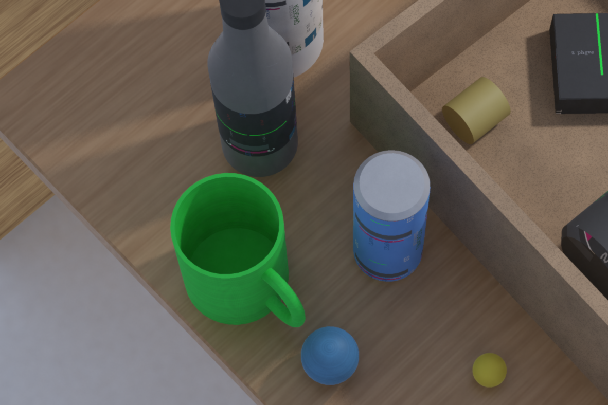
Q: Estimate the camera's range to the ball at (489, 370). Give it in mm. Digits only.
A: 1198
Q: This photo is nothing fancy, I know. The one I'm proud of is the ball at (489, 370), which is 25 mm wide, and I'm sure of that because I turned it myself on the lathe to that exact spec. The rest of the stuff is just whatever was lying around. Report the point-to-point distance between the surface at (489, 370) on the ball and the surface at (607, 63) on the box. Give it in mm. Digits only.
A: 269
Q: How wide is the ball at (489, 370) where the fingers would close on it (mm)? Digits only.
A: 25
